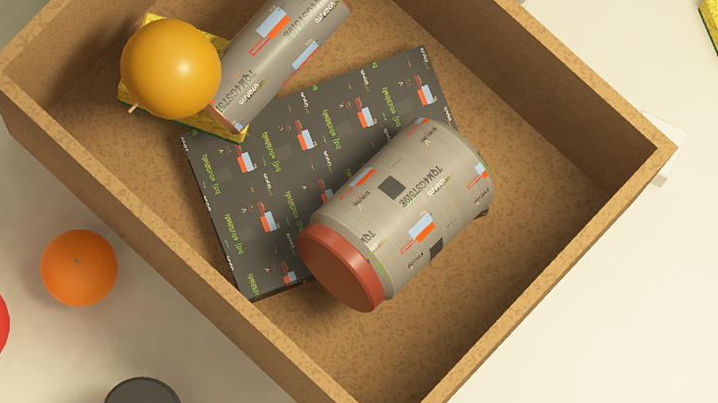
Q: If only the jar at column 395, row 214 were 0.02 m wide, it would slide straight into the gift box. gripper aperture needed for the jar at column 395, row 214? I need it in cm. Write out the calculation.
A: Distance ≈ 192.7 cm
Endpoints: (356, 173), (436, 255)
Size in pixels = √((436 − 356)² + (255 − 173)²) = 115 px
Focal length ≈ 2570 px
Actual size = distance × size in pixels ÷ focal length = 192.7 × 115 ÷ 2570 = 8.6 cm
